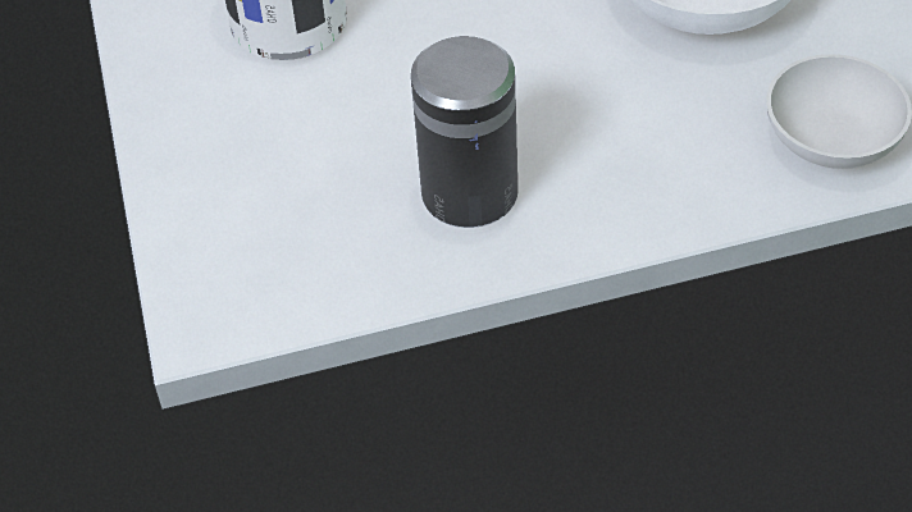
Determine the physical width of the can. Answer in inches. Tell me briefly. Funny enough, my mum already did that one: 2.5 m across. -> About 2.5 in, going by the photo. Is 2.5 m a typo?
